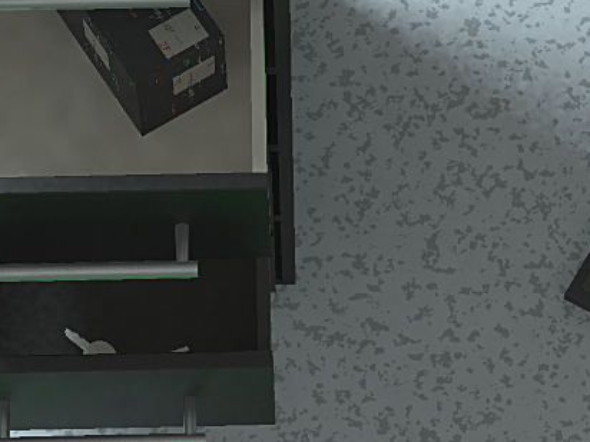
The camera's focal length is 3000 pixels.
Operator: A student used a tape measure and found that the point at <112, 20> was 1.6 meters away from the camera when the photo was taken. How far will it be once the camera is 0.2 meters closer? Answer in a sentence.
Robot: Going by the figure you gave, it's 1.4 meters.
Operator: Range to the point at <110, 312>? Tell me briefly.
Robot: 1.71 meters from the camera.
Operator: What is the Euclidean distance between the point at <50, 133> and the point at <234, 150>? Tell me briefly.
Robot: Straight line: 0.1 meters.
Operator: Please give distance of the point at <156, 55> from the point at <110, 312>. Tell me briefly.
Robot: 0.19 meters
